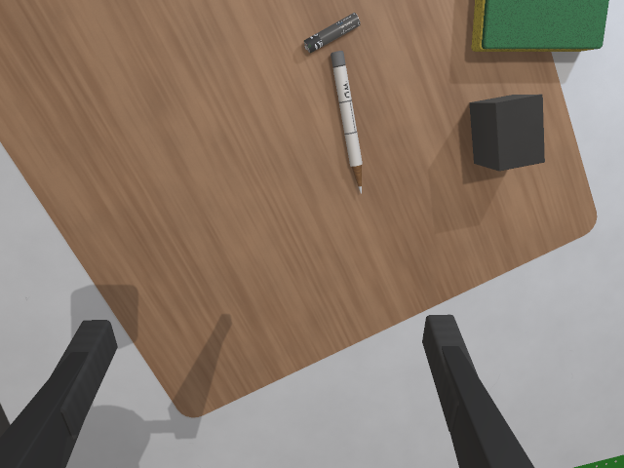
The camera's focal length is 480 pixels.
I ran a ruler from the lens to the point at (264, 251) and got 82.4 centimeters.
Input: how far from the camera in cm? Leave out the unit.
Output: 82.4
